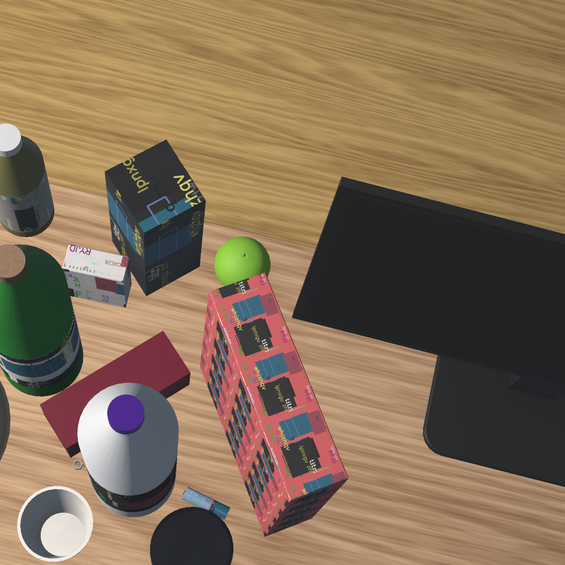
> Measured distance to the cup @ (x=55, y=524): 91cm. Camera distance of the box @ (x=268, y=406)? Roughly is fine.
76cm
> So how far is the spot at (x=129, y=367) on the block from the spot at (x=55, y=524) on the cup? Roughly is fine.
13cm
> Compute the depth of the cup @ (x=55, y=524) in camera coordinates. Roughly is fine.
91cm
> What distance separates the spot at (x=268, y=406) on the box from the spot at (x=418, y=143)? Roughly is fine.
114cm
